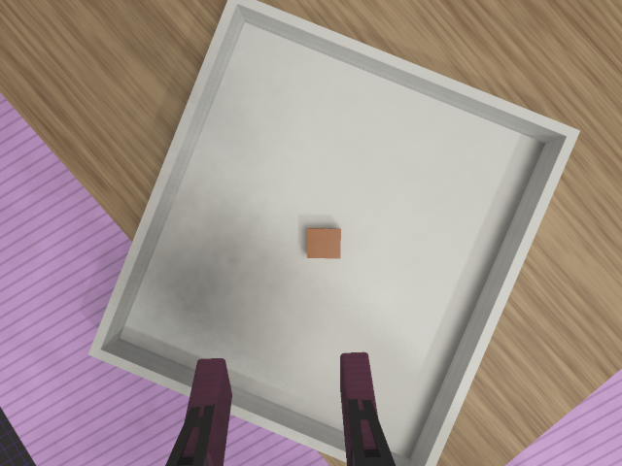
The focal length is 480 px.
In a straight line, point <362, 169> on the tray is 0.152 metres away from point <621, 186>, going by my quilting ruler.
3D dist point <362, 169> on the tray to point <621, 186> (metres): 0.152
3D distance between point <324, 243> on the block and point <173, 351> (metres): 0.113
